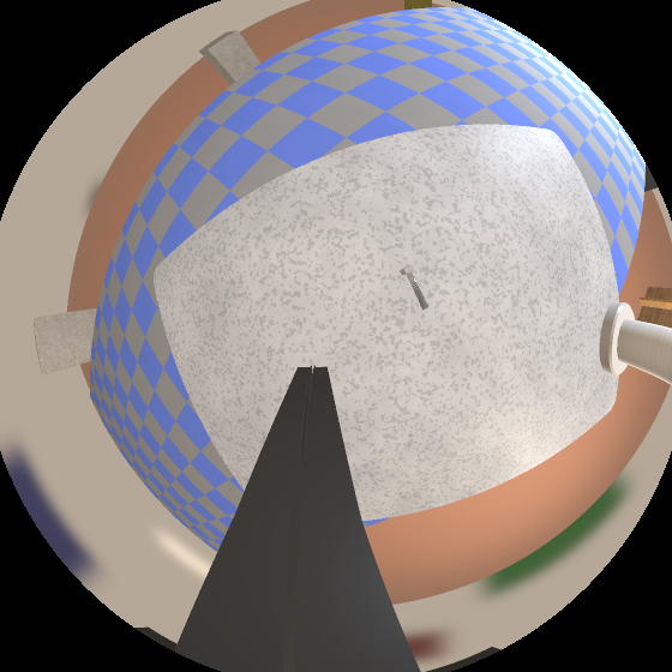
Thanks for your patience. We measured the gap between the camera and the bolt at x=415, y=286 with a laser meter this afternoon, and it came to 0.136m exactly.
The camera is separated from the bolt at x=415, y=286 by 0.136m.
